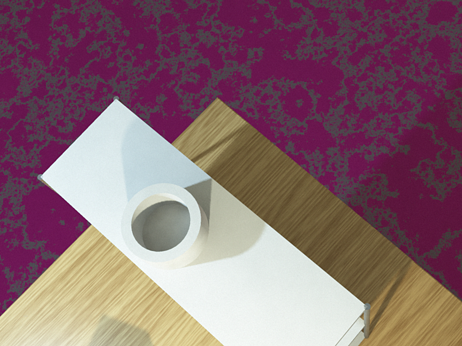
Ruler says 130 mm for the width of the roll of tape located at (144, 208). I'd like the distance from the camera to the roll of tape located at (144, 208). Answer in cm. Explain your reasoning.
Actual span = 13.0 cm (from the question)
Endpoints: (134, 195), (196, 257)
Span in pixels = √((196 − 134)² + (257 − 195)²) = 88 px
Focal length ≈ 720 px
Distance from the camera = focal length × actual span ÷ span in pixels = 720 × 13.0 ÷ 88 = 106.4 cm
